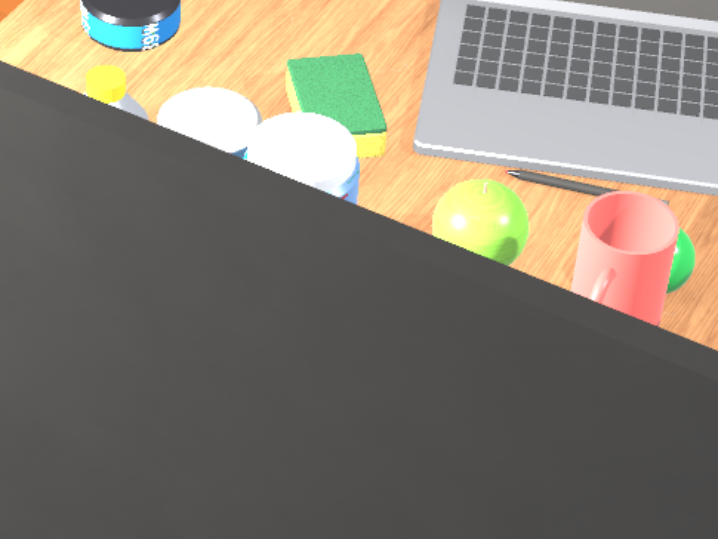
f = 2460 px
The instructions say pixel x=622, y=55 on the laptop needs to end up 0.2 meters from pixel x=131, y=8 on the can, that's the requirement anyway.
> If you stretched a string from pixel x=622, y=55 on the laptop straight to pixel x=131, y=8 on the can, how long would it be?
0.4 meters
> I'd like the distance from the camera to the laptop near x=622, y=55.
2.1 meters
